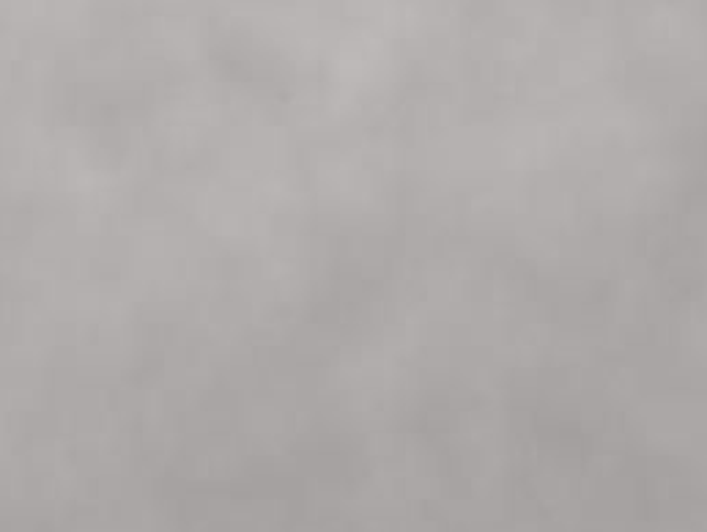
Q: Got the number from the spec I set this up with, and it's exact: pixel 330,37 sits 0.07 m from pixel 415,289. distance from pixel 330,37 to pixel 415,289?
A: 0.07 m.
